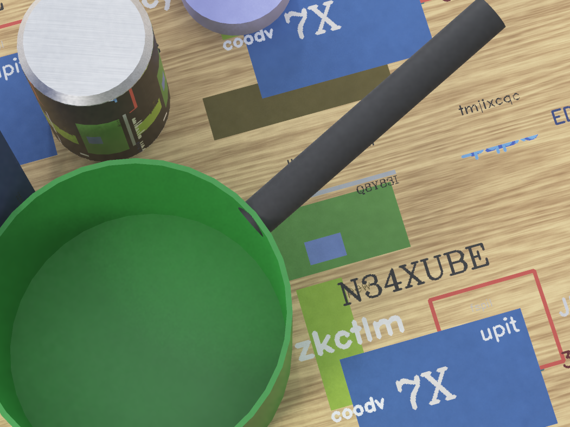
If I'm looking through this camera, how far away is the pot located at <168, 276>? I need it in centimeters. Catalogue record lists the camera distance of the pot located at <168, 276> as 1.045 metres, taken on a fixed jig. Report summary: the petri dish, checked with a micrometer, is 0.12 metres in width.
104.5 cm
